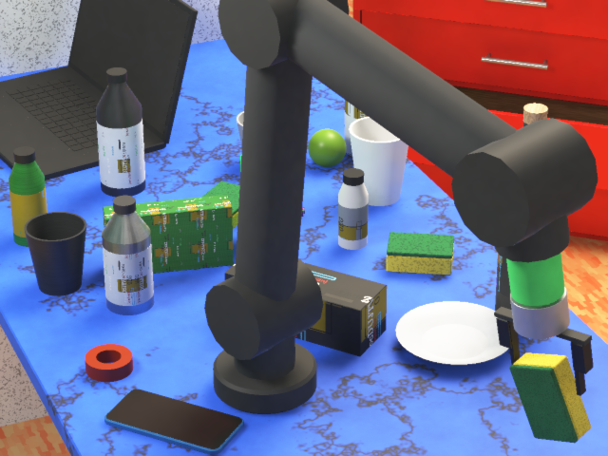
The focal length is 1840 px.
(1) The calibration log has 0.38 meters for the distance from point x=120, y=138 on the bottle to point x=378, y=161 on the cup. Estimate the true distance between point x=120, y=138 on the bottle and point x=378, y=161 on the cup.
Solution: 0.38 meters
